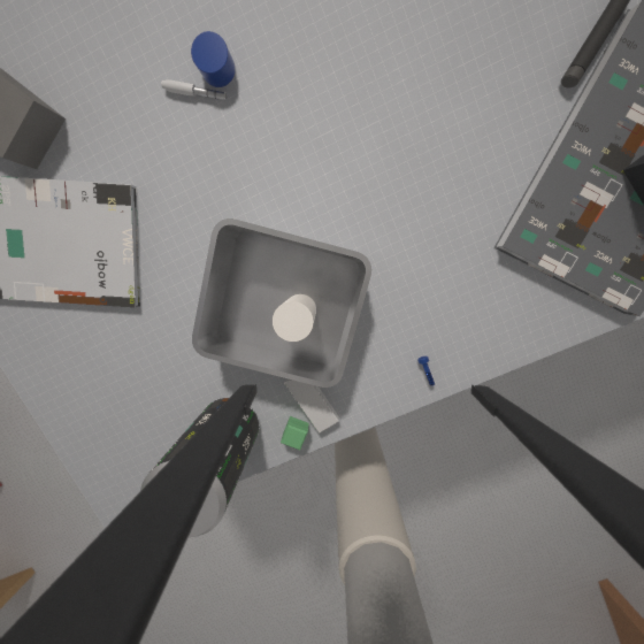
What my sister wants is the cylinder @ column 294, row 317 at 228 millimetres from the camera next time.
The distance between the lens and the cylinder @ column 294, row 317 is 252 millimetres.
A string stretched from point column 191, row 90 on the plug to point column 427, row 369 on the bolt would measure 354 millimetres.
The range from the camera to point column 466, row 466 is 1162 millimetres.
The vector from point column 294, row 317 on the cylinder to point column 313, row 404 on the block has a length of 120 millimetres.
